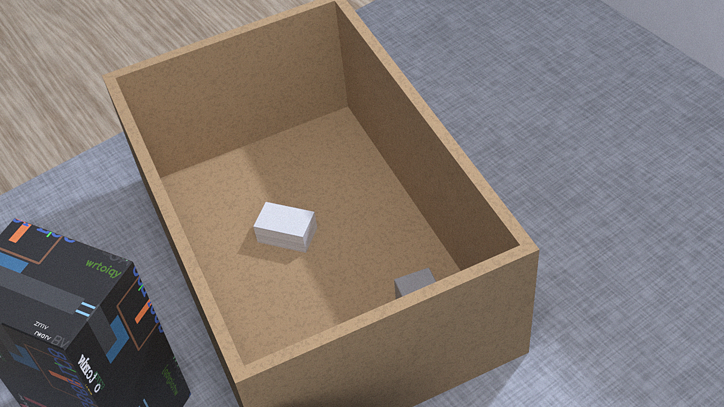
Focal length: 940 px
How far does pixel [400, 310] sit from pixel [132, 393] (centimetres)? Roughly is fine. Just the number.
18
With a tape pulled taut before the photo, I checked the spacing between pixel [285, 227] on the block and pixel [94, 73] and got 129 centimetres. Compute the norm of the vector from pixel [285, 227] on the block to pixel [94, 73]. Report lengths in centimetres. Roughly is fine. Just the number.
129
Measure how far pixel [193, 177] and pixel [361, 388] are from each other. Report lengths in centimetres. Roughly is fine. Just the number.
28
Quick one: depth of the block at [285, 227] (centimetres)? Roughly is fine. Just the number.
73
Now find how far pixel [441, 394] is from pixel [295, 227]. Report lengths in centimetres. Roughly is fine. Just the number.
18
